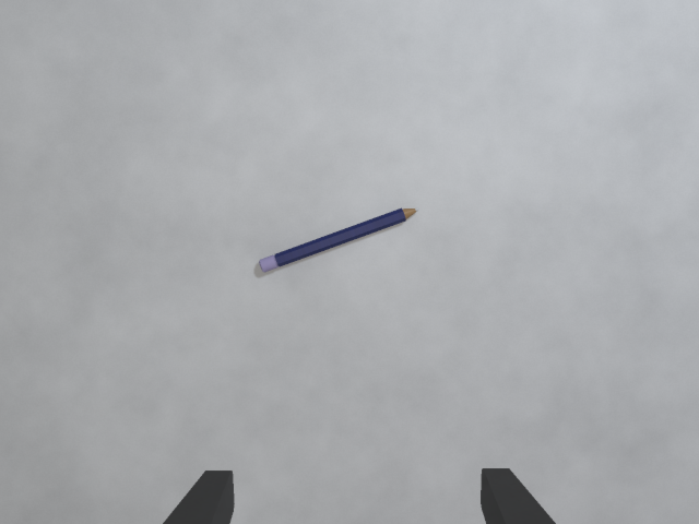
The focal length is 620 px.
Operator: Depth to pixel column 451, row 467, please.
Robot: approximately 424 millimeters
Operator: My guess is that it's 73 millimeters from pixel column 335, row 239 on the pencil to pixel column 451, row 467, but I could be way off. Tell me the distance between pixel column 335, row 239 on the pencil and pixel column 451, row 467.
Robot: approximately 175 millimeters
